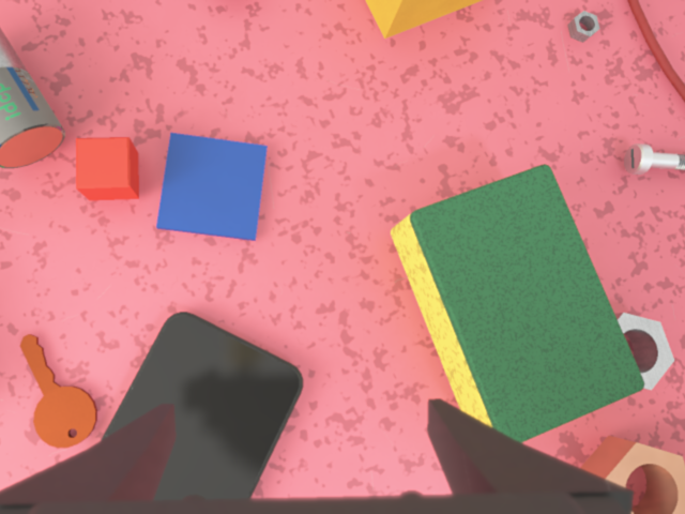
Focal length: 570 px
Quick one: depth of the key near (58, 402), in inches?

9.5

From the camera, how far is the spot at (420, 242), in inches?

9.6

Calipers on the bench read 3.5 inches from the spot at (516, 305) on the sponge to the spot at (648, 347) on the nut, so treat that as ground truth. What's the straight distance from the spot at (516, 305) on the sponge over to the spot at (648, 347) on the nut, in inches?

3.5

